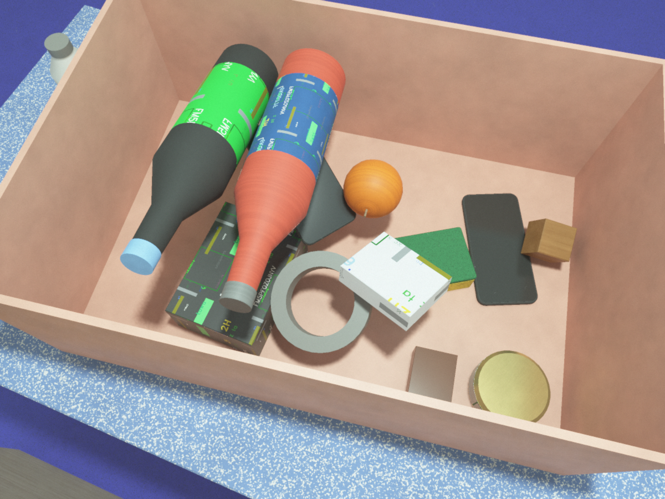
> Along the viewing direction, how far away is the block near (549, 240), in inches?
about 25.4 inches
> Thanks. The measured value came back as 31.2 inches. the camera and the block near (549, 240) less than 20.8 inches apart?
no
